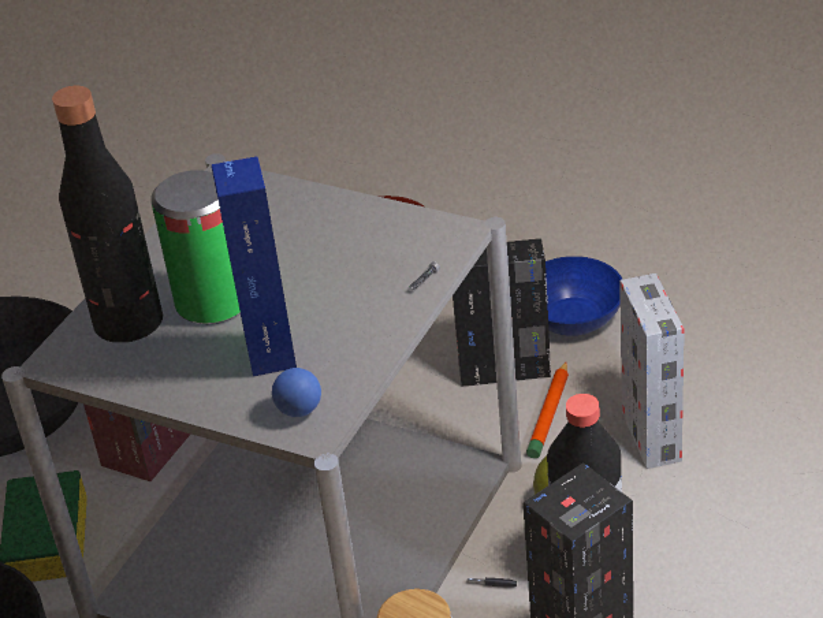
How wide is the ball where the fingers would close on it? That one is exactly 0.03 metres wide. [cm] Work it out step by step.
True size: about 3.0 cm (as stated)
Answer: 3.0 cm
